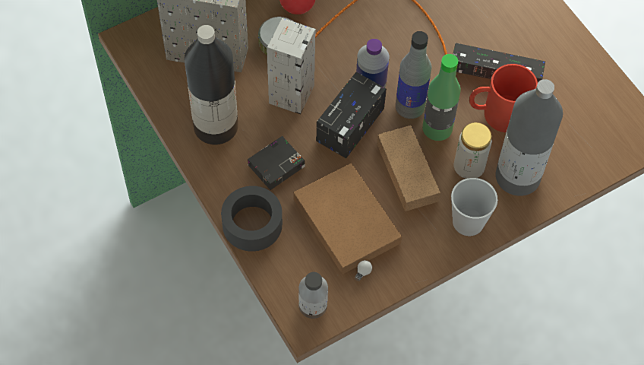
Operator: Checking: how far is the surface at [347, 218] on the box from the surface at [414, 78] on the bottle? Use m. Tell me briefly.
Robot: Looks like 0.3 m.
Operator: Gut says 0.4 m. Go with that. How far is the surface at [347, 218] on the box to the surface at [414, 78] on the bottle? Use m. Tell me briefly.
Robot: I'd say 0.3 m.
